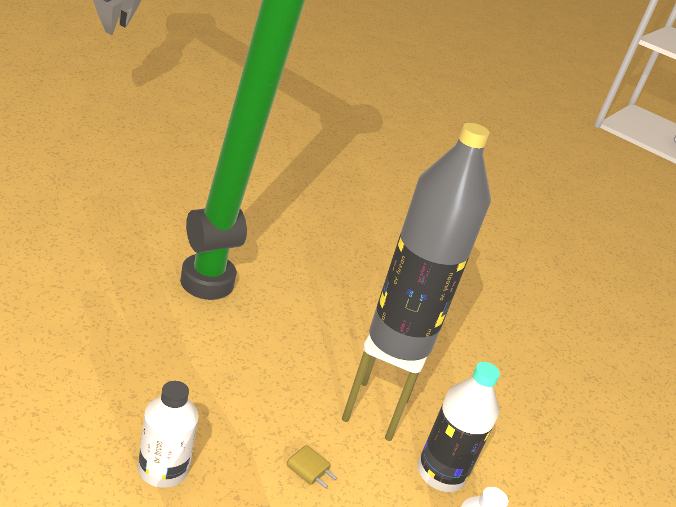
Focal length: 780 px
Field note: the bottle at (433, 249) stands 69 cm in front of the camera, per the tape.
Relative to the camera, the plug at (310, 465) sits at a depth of 75 cm.
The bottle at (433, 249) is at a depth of 69 cm.
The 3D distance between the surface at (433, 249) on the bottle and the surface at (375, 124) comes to 80.3 cm.
